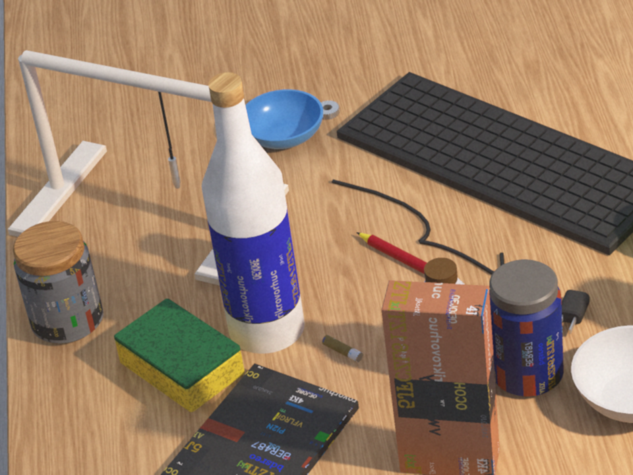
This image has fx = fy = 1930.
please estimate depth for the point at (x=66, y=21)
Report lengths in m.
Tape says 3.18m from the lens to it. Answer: 3.18
